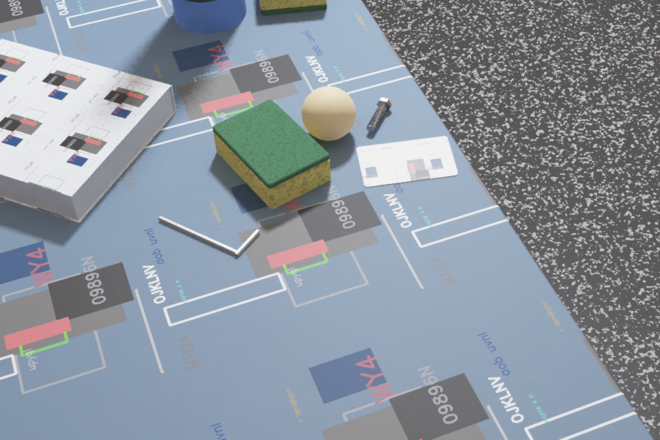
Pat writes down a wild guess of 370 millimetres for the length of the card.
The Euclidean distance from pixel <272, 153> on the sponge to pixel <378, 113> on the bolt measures 123 millimetres.
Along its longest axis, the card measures 86 millimetres.
